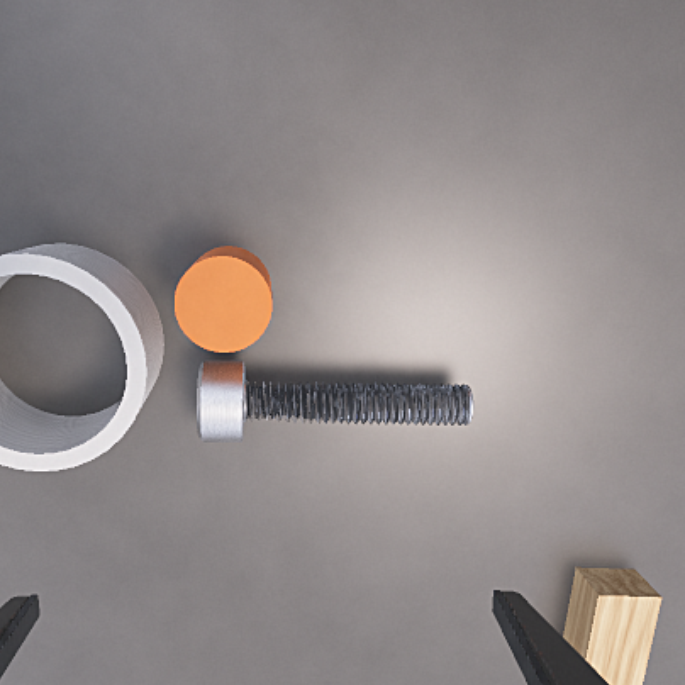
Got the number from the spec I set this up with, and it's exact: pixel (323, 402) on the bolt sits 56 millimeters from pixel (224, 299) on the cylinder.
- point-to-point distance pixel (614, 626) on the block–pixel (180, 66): 274 millimeters
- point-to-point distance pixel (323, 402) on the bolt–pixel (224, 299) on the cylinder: 56 millimeters
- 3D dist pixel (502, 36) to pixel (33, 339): 203 millimeters
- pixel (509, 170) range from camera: 254 millimeters
